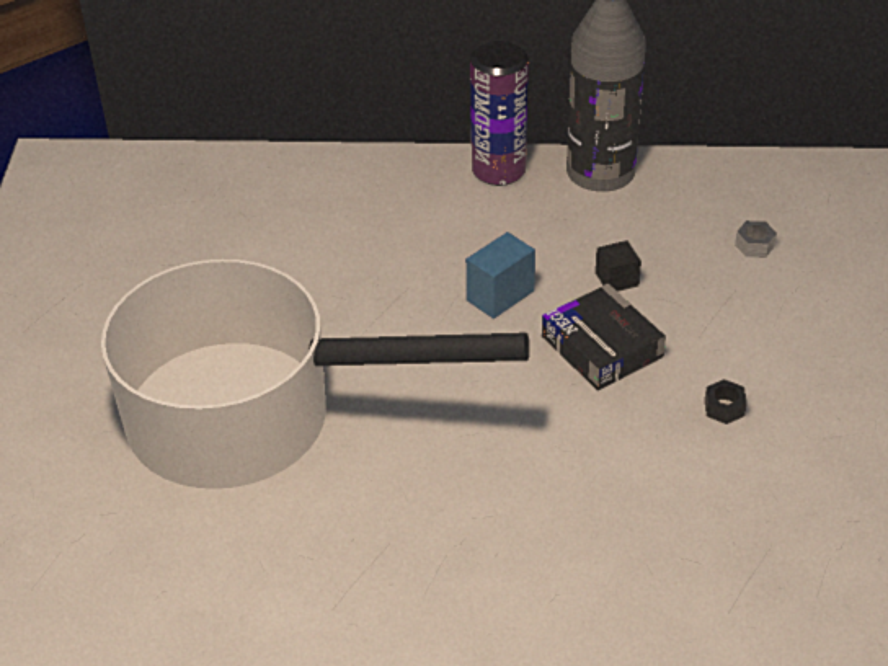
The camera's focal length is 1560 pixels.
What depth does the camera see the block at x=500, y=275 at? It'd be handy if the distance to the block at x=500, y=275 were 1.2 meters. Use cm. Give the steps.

Actual span ≈ 7.2 cm
Opposite edges: (467, 297), (535, 252)
Span in the image = √((535 − 467)² + (297 − 252)²) = 82 px
Distance = focal length × actual span / span in the image = 1560 × 7.2 / 82 = 137.0 cm
